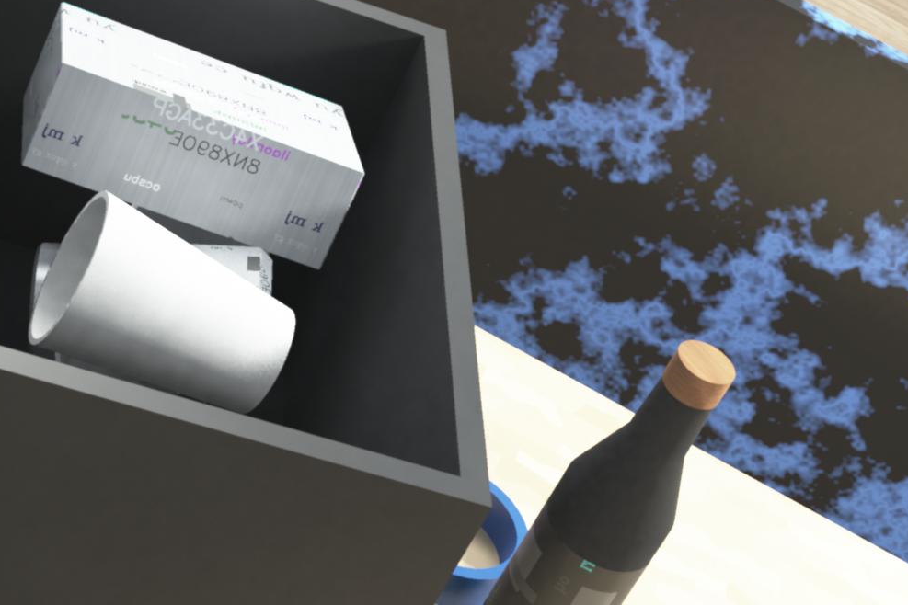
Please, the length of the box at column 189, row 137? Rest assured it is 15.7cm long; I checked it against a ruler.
15.7cm.
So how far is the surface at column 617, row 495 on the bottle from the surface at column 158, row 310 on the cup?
About 22.3cm.
